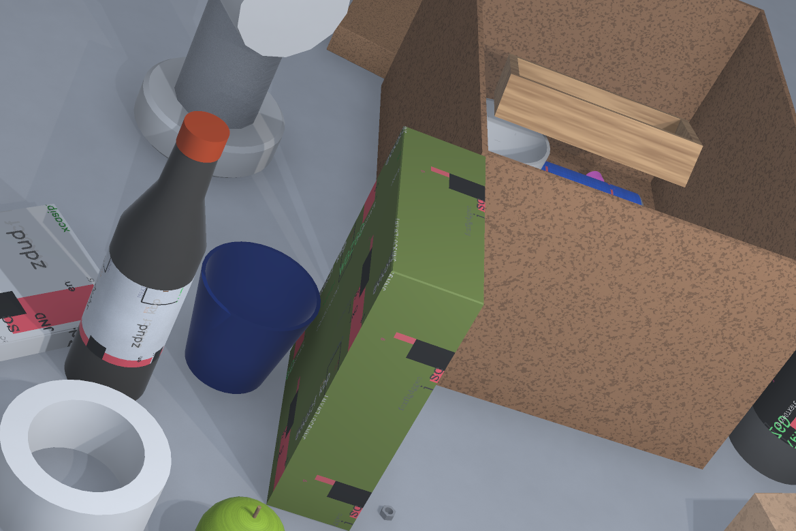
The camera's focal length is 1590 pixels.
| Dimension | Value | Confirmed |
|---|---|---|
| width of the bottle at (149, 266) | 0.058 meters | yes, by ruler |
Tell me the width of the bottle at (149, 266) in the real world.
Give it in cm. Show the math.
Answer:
True span: about 5.8 cm (from the question)
So the width is 5.8 cm.
